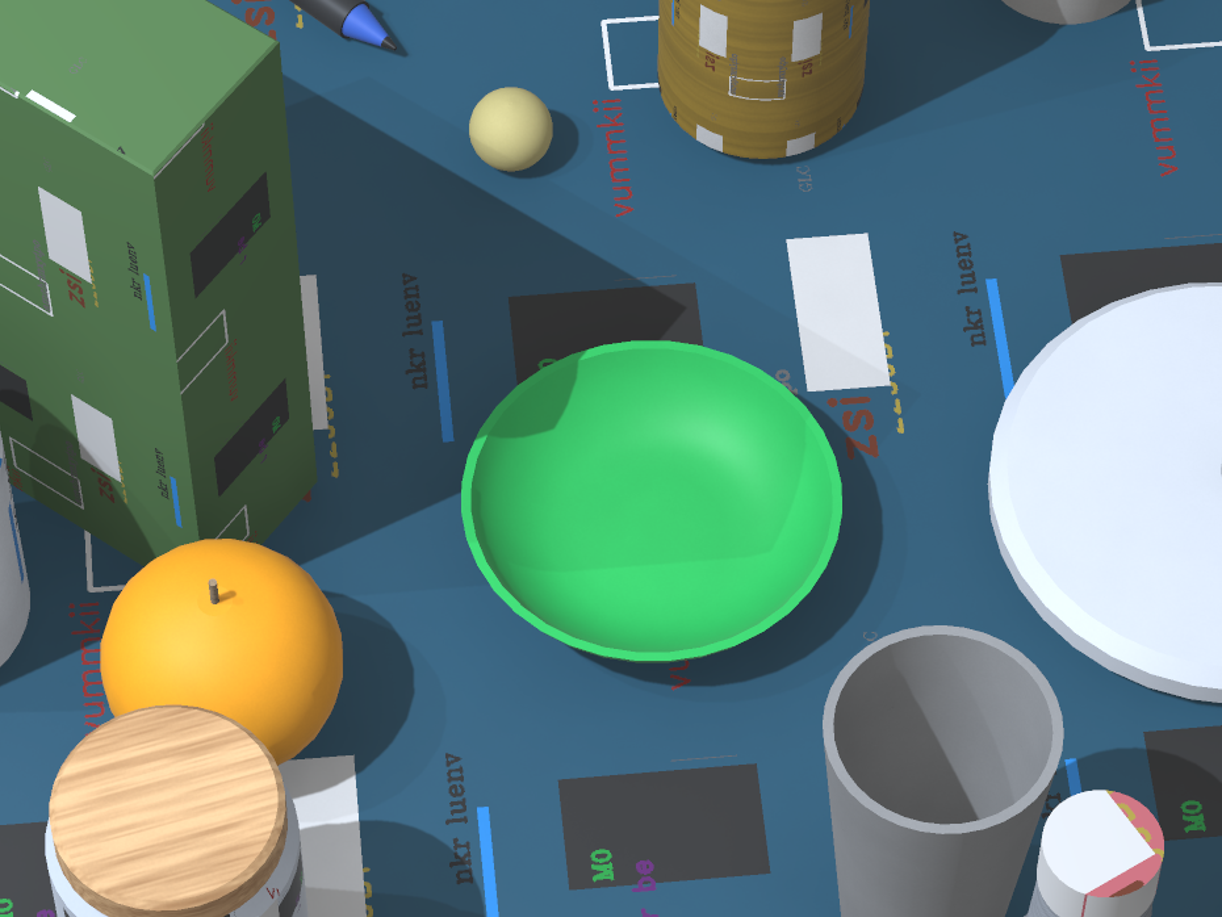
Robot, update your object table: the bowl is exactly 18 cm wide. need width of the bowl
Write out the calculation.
Physical span ≈ 18.0 cm (as stated)
No estimate is needed, so the answer is 18.0 cm.
